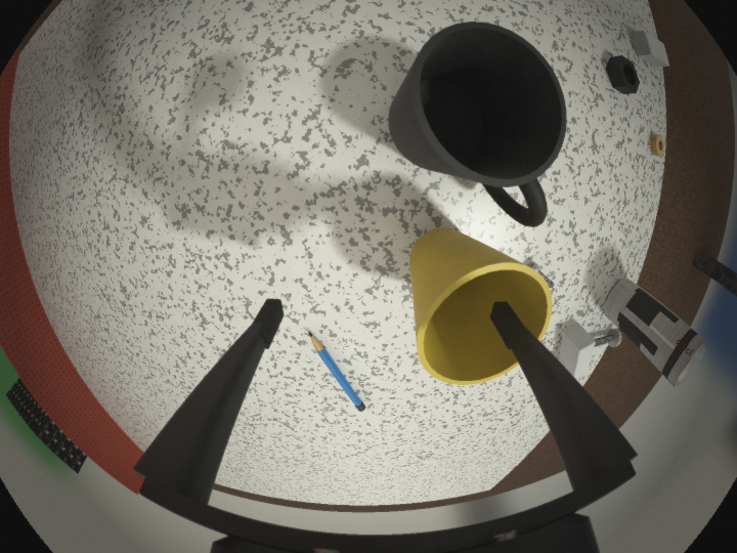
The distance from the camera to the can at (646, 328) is 5.6 inches.
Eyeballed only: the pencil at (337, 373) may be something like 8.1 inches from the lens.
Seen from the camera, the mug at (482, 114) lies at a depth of 5.3 inches.
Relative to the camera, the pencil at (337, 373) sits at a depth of 8.8 inches.
